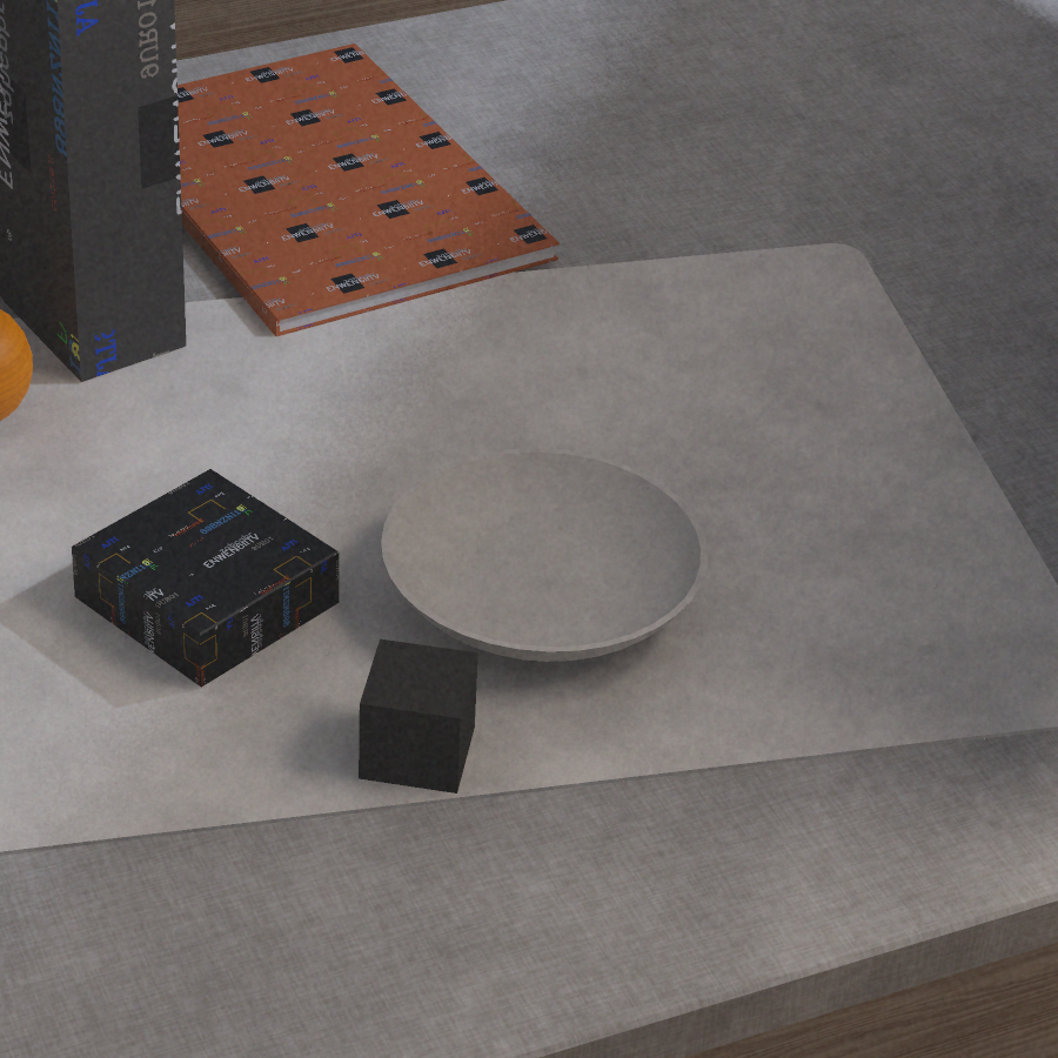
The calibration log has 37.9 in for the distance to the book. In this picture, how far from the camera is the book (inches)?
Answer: 37.9 in
